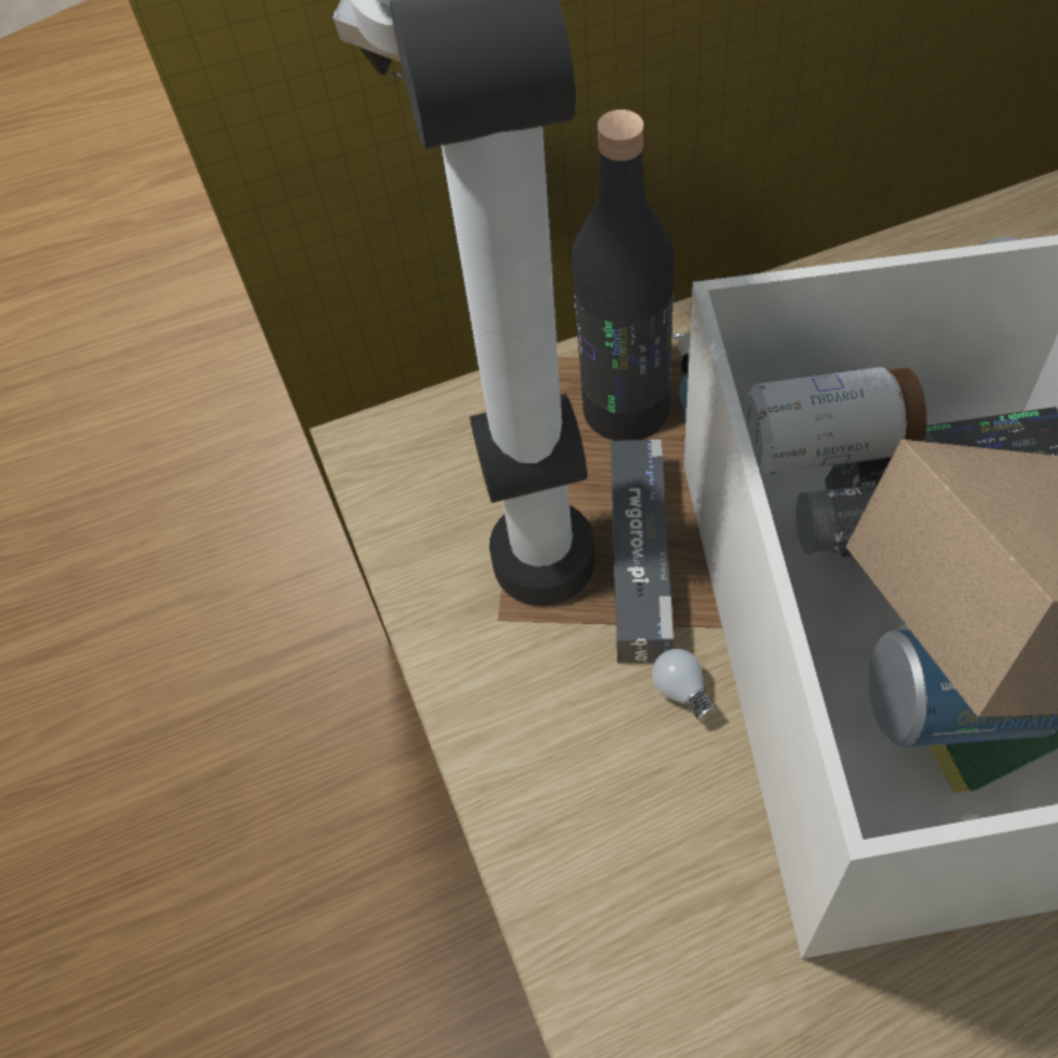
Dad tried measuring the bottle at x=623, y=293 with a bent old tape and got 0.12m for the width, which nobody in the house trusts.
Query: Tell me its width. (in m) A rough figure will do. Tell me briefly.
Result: In reality, the bottle at x=623, y=293 is 0.07m wide.
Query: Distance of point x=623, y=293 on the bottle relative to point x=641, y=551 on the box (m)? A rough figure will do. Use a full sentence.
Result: The segment joining point x=641, y=551 on the box and point x=623, y=293 on the bottle has a length of 0.2m.
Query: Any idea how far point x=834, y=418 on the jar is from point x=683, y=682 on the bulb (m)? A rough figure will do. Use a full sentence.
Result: From point x=834, y=418 on the jar to point x=683, y=682 on the bulb it is 0.22m.
